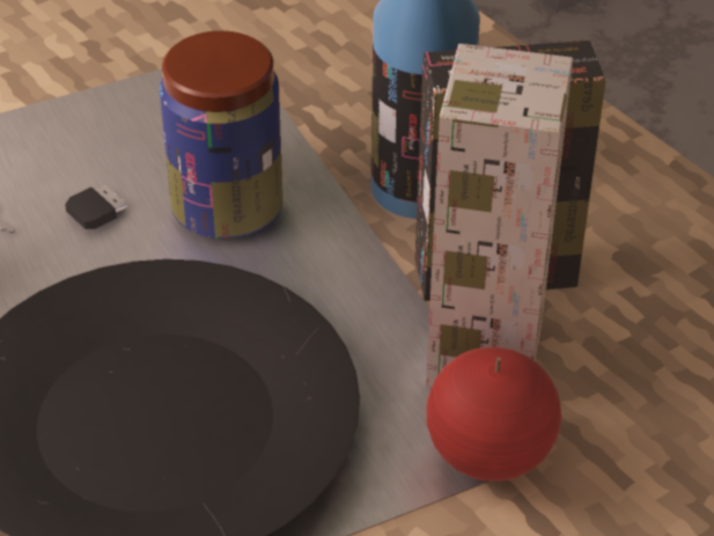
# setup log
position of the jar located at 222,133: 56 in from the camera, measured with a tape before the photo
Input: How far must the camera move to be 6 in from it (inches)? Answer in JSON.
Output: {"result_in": 50}
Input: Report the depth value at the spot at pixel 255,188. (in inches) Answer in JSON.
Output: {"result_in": 58.2}
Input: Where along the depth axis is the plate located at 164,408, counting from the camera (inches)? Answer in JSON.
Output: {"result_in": 53.5}
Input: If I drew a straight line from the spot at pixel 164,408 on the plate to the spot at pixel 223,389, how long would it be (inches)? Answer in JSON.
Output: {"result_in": 2.1}
